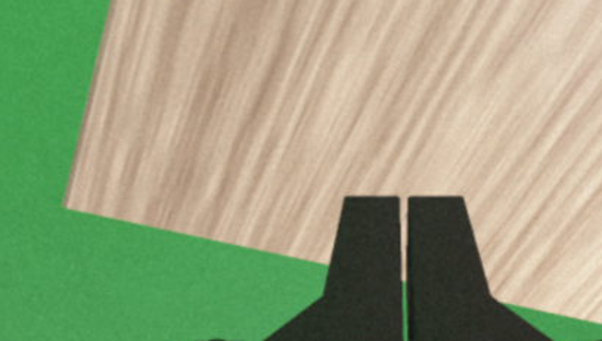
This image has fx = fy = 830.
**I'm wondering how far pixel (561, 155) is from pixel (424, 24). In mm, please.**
Approximately 75 mm.

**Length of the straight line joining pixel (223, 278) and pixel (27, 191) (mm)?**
Approximately 387 mm.

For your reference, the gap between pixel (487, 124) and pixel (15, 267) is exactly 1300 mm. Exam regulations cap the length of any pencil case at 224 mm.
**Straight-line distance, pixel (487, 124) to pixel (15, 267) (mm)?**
1300 mm.

